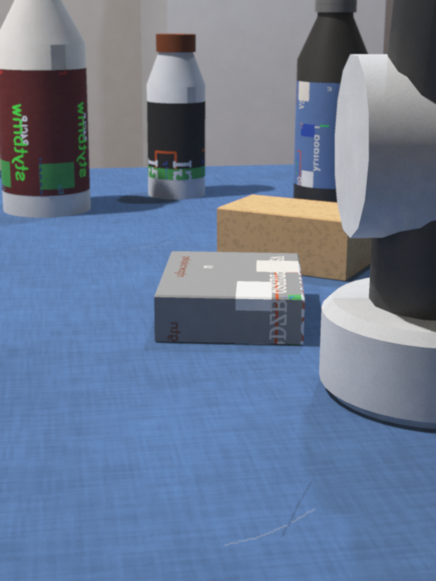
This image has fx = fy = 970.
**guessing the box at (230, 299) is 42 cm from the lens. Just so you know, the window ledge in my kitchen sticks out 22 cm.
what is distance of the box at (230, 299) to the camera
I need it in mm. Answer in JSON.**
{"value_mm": 416}

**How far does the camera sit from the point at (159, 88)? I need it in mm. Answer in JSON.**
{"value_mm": 723}

